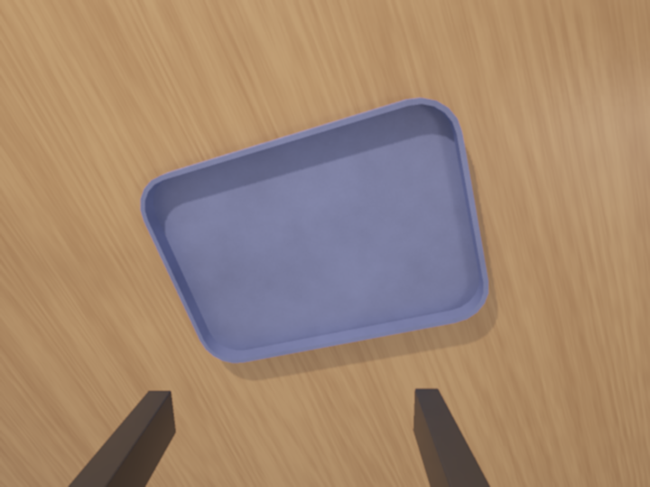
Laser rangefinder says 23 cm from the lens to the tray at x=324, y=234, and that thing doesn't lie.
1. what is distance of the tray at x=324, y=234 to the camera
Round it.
23 cm
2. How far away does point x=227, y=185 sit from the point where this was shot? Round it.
23 cm
